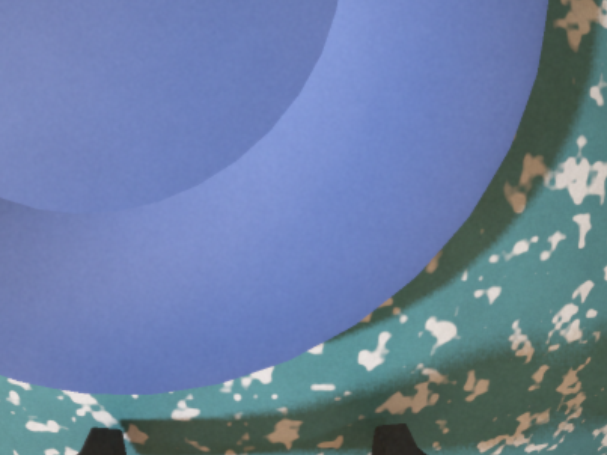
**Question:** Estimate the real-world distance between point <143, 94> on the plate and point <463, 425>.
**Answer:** 12.4 centimeters.

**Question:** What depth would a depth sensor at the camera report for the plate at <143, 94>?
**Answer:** 8.2 centimeters.

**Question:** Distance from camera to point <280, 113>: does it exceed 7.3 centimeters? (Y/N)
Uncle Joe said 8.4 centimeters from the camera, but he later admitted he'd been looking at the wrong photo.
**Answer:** Y.

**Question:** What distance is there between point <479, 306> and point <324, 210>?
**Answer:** 5.4 centimeters.

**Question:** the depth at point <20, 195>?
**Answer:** 8.5 centimeters.

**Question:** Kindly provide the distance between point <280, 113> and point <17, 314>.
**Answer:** 6.8 centimeters.

